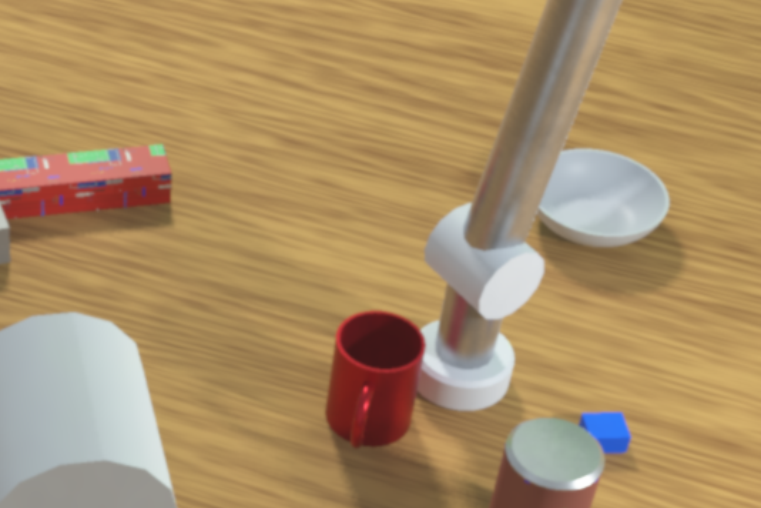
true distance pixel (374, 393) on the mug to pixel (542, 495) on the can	0.18m.
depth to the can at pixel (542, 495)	1.25m.
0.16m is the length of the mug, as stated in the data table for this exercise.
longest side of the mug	0.16m.
